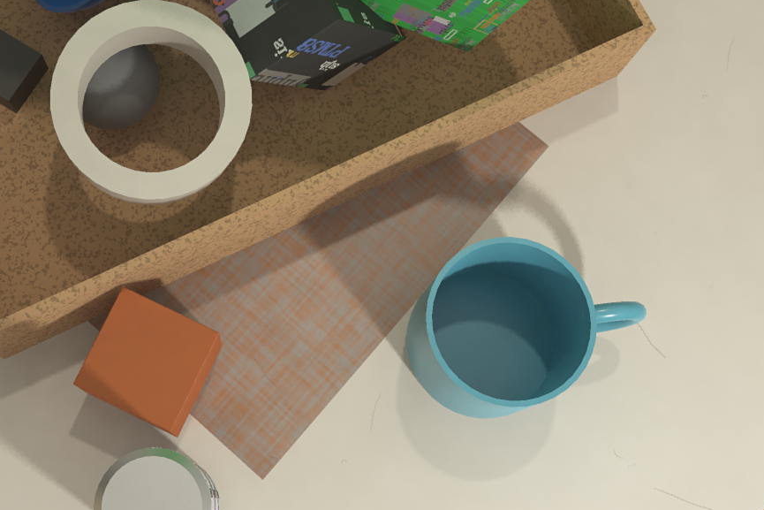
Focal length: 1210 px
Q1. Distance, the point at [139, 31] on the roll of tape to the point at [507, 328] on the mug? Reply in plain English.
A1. They're about 10.5 inches apart.

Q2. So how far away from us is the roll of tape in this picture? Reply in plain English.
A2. I'd say 25.1 inches.

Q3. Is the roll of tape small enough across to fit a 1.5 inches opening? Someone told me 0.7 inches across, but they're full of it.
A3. Nope.

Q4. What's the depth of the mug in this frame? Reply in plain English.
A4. I'd say 27.2 inches.

